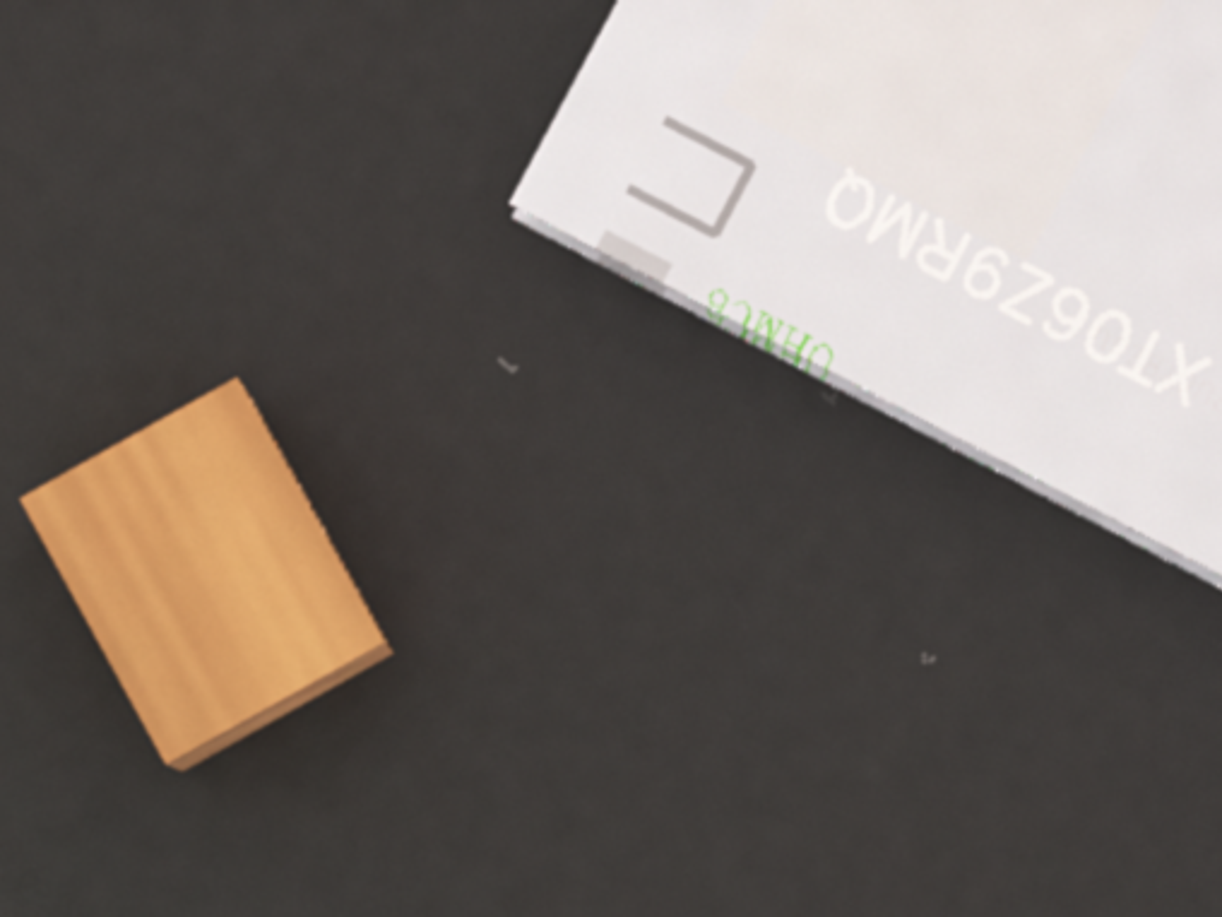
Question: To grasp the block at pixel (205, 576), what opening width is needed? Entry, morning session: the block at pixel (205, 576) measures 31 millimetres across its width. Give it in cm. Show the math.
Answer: Physical size ≈ 3.1 cm (as stated)
There's nothing to calculate: the width is 3.1 cm.
